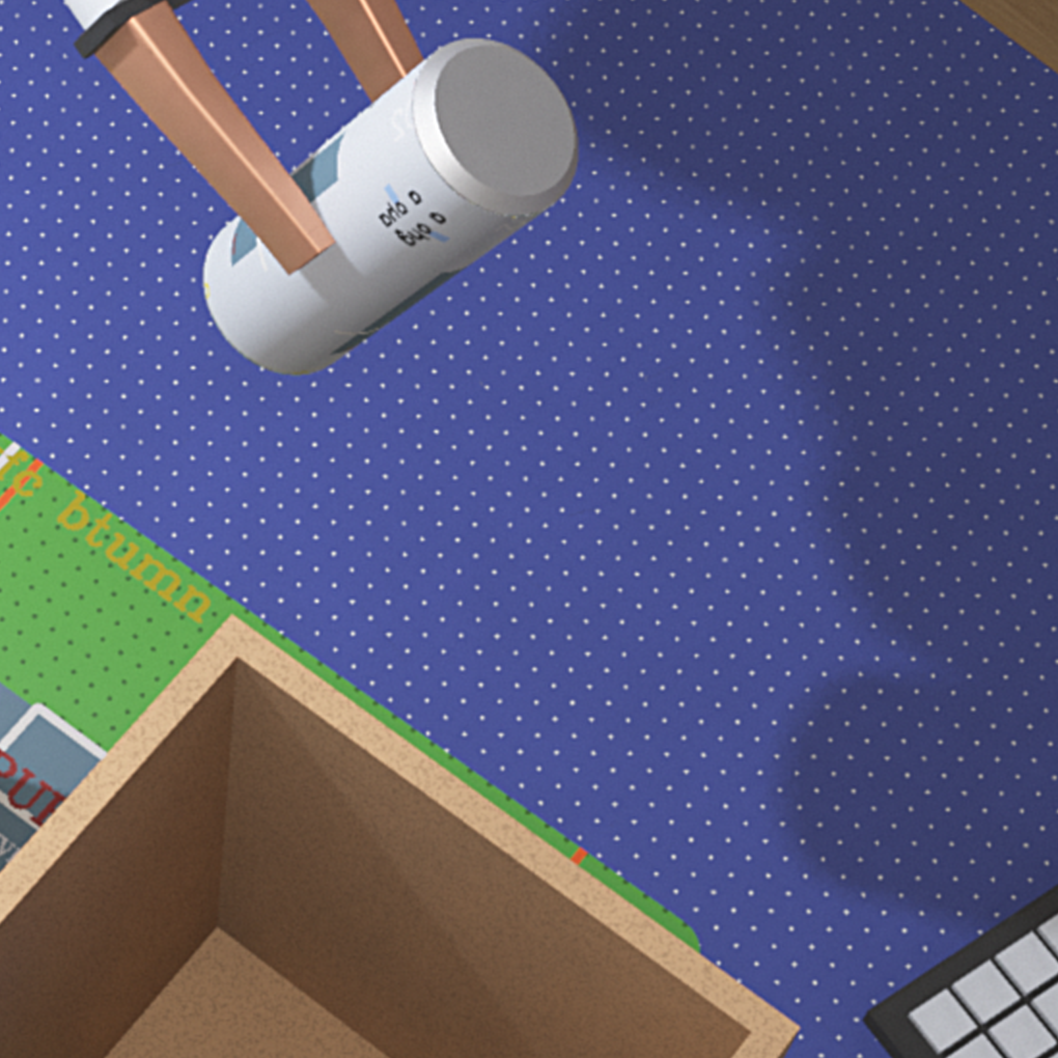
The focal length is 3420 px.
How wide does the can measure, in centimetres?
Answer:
The true width of the can is 5.1 cm.
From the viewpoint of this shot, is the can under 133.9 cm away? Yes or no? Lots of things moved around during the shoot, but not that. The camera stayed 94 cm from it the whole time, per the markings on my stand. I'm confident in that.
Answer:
Yes.
